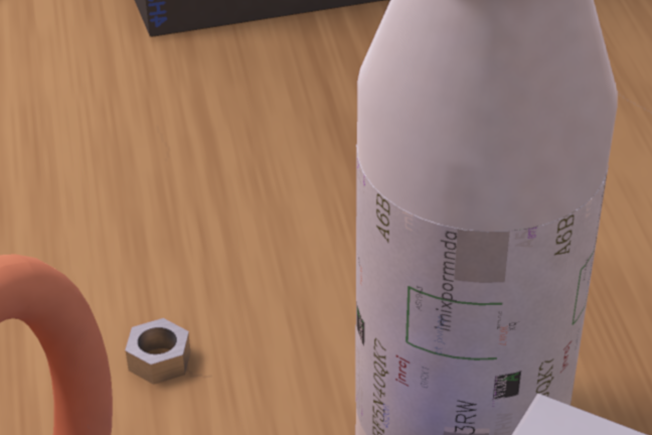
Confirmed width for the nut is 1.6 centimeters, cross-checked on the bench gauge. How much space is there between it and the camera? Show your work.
Actual span = 1.6 cm (your figure)
Endpoints: (126, 356), (189, 346)
Span in pixels = sqrt((189 - 126)^2 + (356 - 346)^2) = 64 px
Focal length: about 1470 px
Distance = focal length * actual span / span in pixels = 1470 * 1.6 / 64 = 36.8 cm
